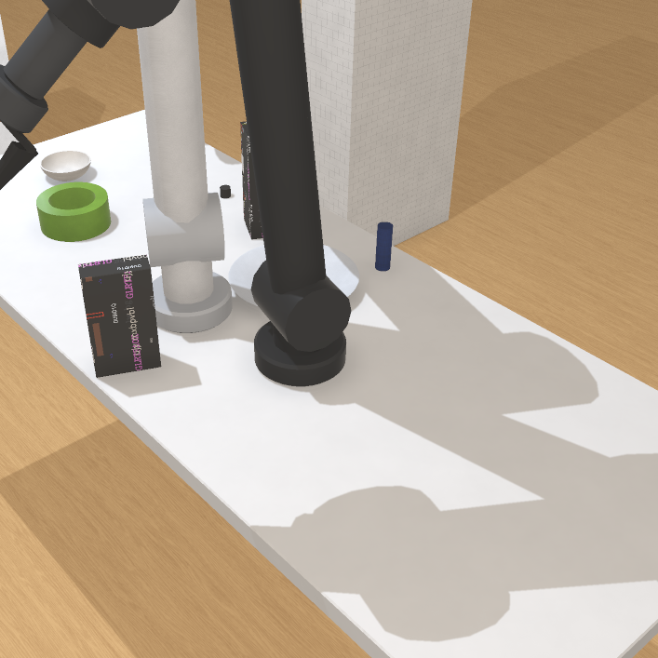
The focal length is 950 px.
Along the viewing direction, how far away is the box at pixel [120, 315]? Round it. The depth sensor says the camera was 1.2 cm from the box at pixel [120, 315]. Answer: About 1.2 m, going by the photo. Is 1.2 cm a typo?
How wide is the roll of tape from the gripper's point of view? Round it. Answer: Just about 0.1 m.
